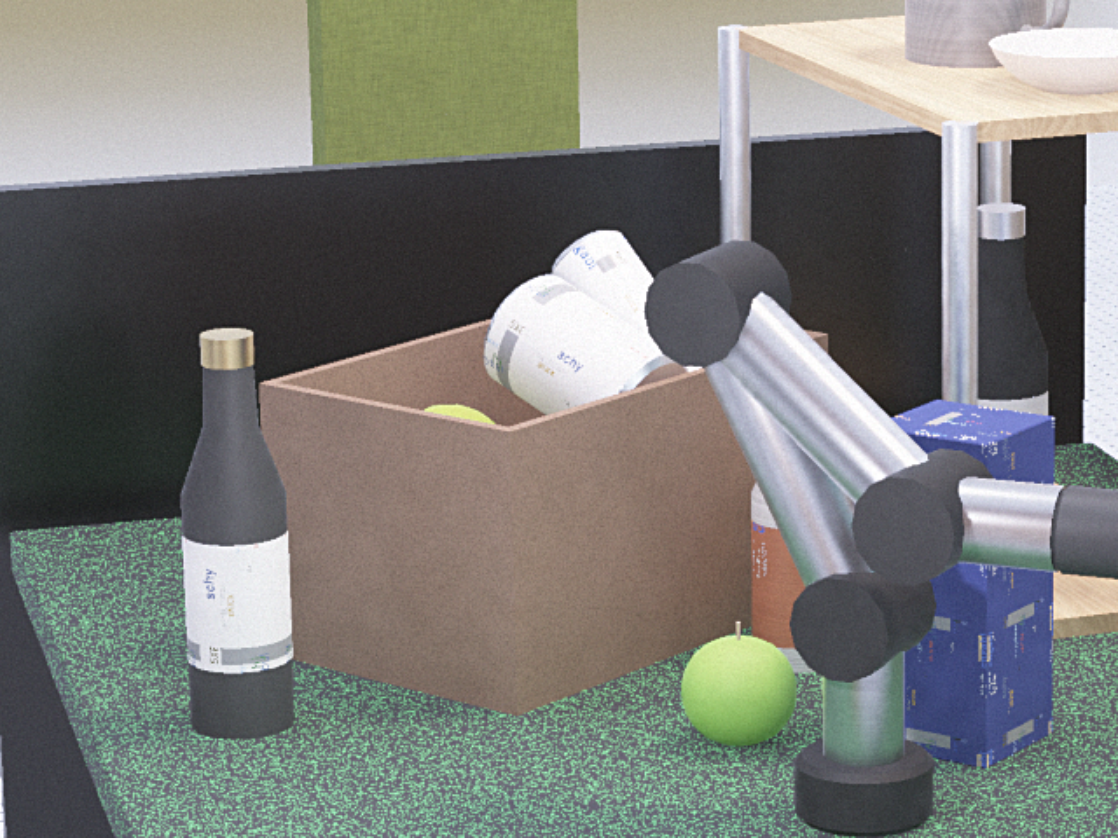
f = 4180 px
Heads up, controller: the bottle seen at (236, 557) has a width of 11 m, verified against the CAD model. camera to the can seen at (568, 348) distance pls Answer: ~2.5 m
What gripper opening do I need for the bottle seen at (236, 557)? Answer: Roughly 0.06 m. The 11 m figure must have the wrong number or unit.
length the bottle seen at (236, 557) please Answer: ~0.23 m
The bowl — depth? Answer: ~2.5 m
